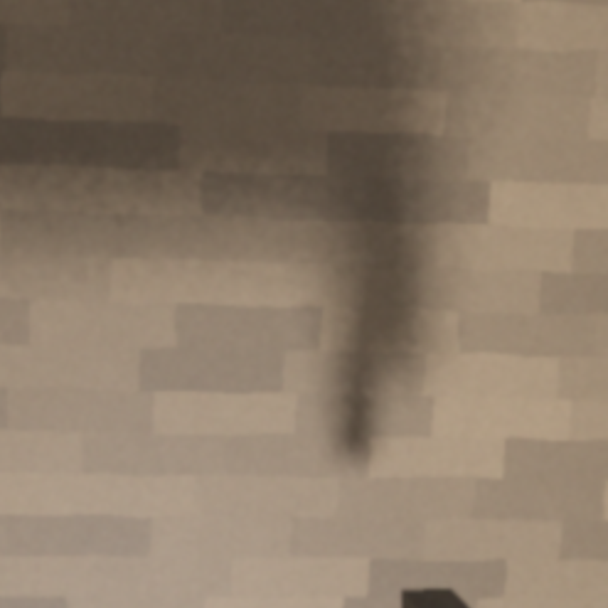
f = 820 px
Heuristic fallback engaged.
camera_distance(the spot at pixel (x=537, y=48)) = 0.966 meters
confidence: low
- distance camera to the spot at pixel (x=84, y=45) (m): 0.153
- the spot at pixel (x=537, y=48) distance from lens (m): 0.173
